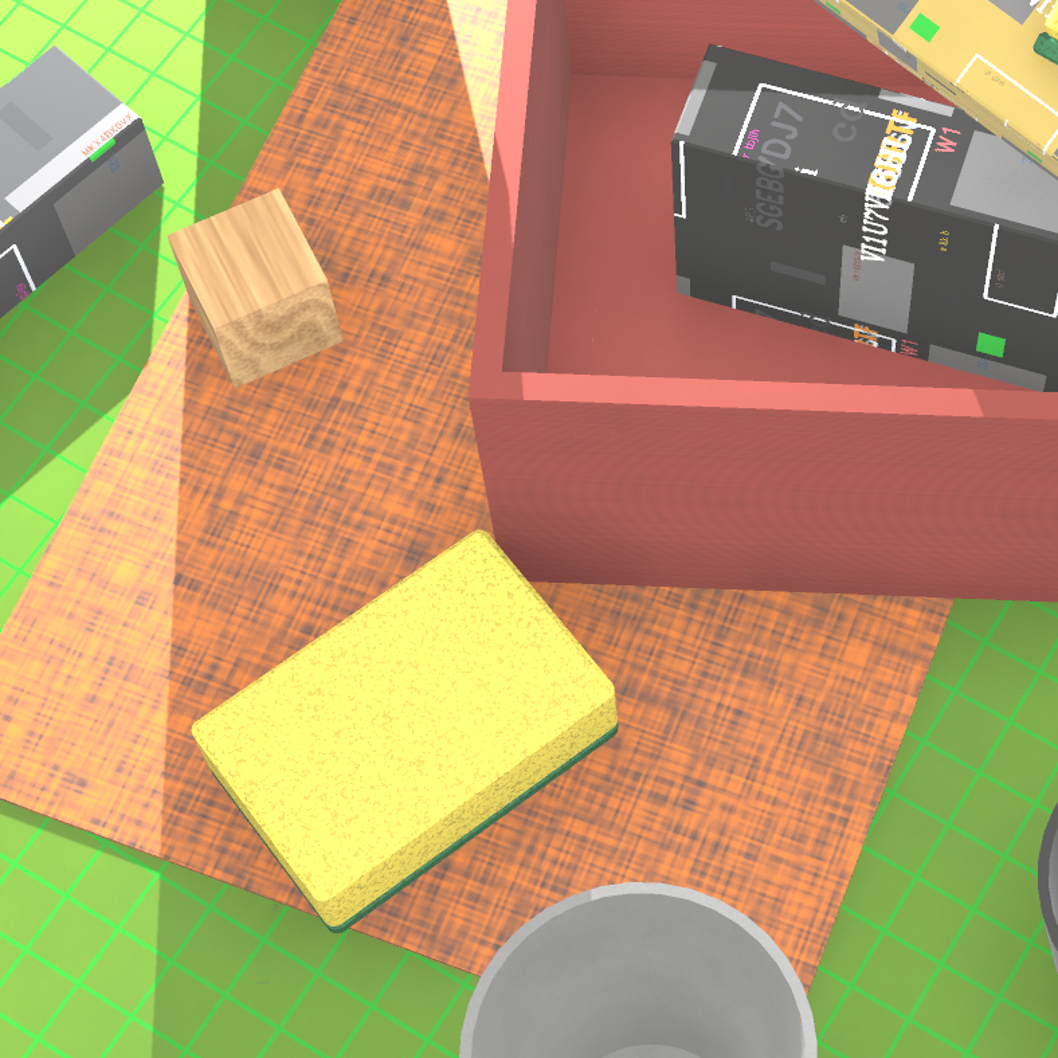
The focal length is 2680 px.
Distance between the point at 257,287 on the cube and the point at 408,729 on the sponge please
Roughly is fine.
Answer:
16 cm.
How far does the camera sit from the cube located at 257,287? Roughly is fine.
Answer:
85 cm.
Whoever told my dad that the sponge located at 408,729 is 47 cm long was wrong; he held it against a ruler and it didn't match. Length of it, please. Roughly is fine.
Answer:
11 cm.
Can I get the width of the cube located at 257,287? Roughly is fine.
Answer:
4 cm.
